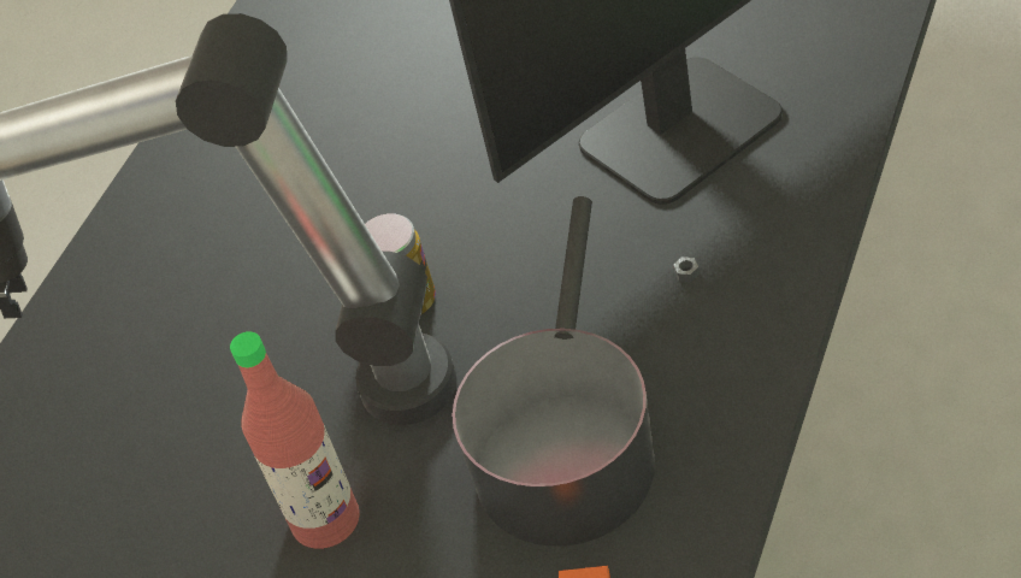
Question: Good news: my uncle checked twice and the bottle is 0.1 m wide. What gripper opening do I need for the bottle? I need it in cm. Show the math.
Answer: True size ≈ 10.0 cm, as given
There's nothing to calculate: the width is 10.0 cm.
